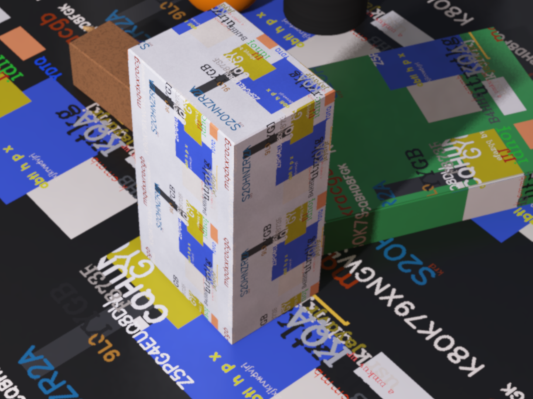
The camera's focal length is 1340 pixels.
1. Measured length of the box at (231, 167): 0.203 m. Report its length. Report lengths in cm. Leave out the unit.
20.3
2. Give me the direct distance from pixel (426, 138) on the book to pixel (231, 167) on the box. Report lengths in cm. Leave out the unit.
23.3
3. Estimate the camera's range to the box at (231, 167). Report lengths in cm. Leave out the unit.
71.2
